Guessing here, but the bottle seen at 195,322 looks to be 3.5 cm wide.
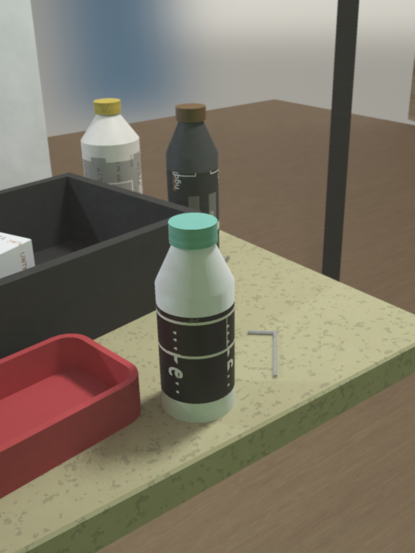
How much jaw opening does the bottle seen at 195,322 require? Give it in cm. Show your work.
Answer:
Distance ≈ 41.6 cm
Edges: (157, 318), (234, 317)
Apparent size = √((234 - 157)² + (318 - 317)²) = 77 px
Focal length ≈ 660 px
Real size = distance · apparent size / focal length = 41.6 · 77 / 660 = 4.9 cm
